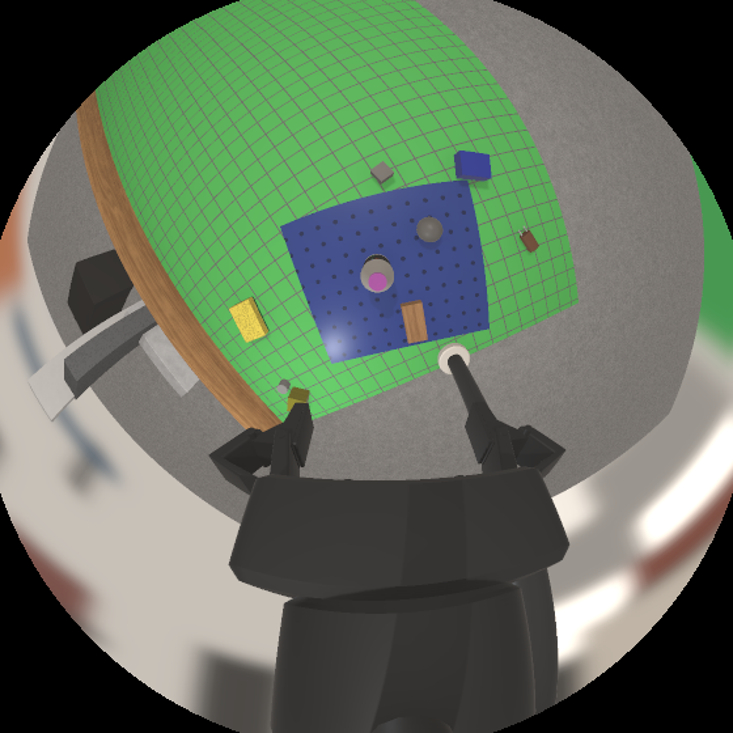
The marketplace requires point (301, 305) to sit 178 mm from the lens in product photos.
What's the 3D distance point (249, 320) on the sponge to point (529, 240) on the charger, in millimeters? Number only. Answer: 730
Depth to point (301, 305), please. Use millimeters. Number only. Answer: 577
